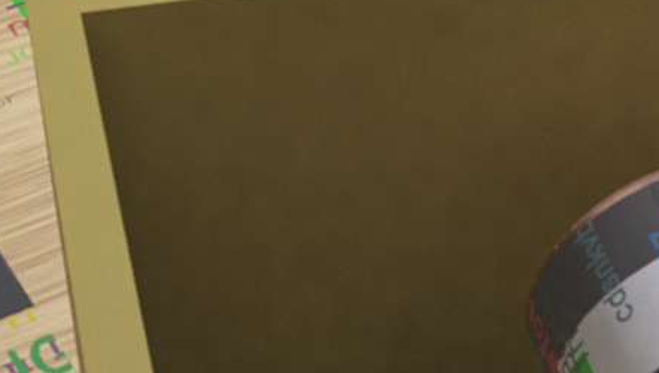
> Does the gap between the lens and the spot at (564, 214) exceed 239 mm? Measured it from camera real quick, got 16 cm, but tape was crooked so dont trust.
Yes.
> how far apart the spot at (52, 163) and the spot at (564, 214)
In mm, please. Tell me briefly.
Just about 110 mm.
